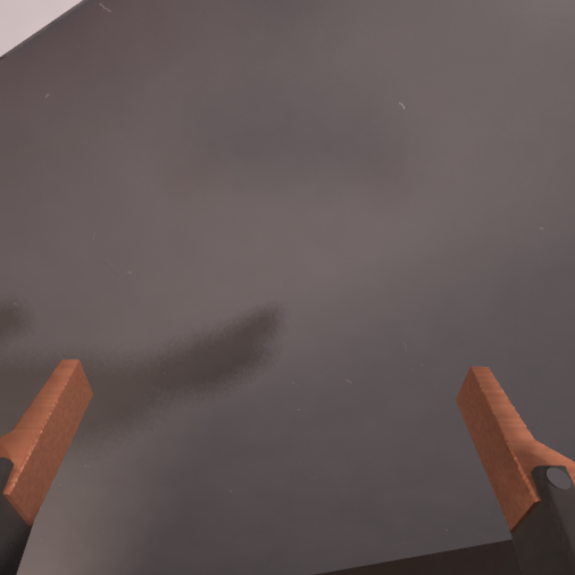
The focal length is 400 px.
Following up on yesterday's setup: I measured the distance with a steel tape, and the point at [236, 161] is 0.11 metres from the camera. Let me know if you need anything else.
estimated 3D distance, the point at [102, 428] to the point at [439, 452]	0.155 metres
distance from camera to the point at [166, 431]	0.185 metres
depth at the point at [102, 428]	0.184 metres
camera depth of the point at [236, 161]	0.11 metres
